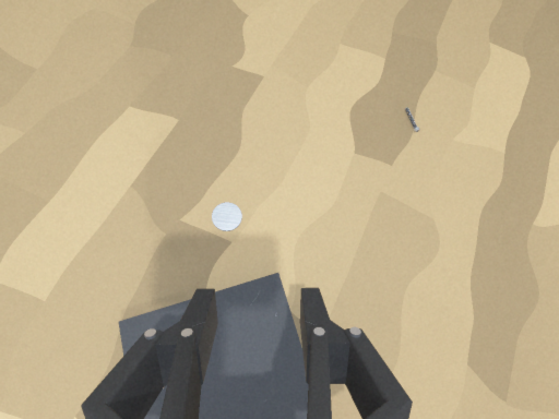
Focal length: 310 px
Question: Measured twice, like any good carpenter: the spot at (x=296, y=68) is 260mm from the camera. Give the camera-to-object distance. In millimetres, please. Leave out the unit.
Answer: 260

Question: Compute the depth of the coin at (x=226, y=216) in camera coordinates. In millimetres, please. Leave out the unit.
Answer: 210

